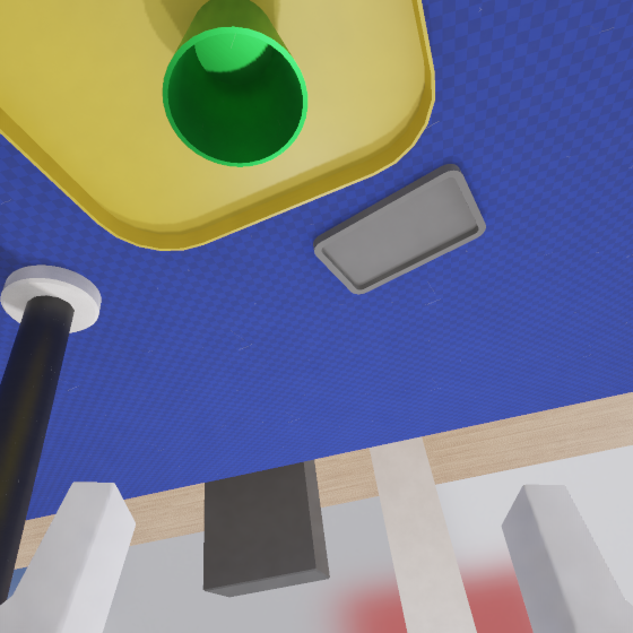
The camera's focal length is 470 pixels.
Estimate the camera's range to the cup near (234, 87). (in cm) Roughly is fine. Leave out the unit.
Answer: 34
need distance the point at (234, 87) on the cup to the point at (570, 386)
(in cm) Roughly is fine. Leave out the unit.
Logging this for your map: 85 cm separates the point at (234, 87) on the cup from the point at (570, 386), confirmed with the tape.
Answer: 85
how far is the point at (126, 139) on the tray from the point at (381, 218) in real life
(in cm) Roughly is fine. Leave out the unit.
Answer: 26
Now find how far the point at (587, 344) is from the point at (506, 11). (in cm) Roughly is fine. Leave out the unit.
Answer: 60
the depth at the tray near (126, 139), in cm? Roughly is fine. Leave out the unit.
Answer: 39
